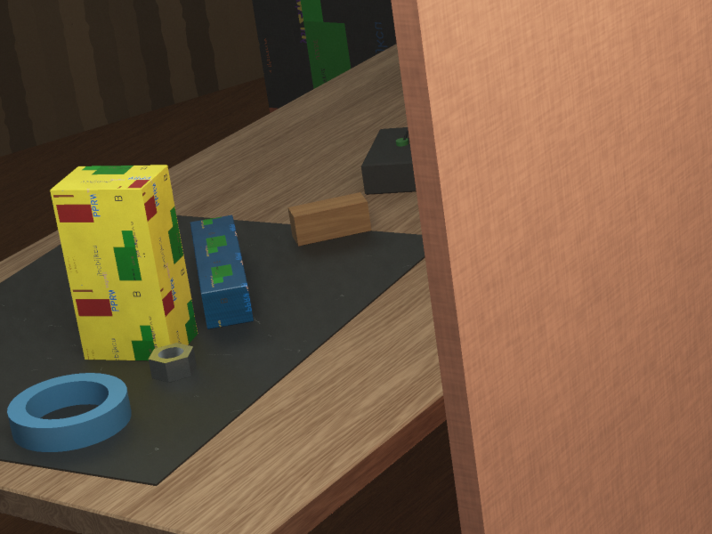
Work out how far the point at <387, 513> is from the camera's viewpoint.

Approximately 3.27 meters

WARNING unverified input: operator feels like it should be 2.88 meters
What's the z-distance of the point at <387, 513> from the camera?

Approximately 3.27 meters

